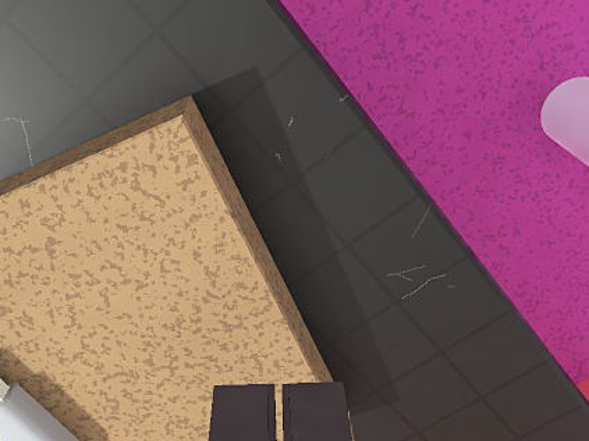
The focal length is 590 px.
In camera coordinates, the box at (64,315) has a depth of 0.2 metres.
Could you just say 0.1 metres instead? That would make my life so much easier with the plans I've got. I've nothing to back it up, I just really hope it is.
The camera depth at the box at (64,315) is 0.2 metres.
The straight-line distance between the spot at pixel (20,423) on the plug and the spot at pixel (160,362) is 0.05 metres.
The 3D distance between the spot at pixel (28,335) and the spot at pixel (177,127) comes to 0.09 metres.
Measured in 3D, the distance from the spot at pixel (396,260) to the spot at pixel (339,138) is 0.05 metres.
